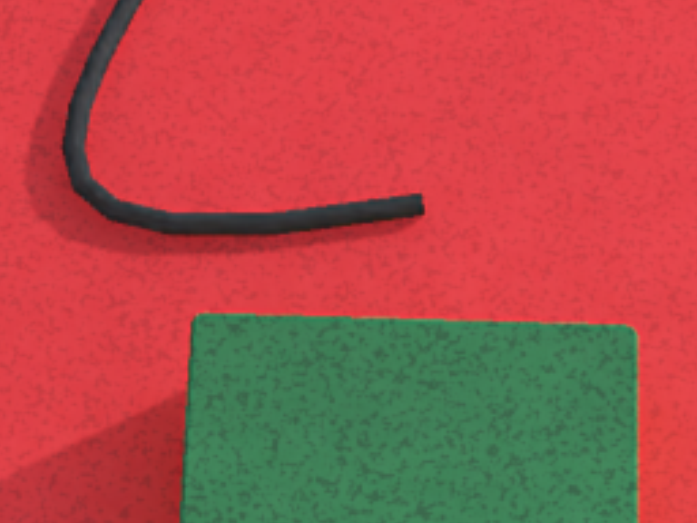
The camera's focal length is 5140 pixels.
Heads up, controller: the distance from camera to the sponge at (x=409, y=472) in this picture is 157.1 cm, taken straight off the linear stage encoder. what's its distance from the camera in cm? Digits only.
157.1
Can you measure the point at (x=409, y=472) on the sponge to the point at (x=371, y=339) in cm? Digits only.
5.1
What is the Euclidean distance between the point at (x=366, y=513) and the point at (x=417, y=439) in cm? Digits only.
3.1
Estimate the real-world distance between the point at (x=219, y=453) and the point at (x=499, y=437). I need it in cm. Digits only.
8.6
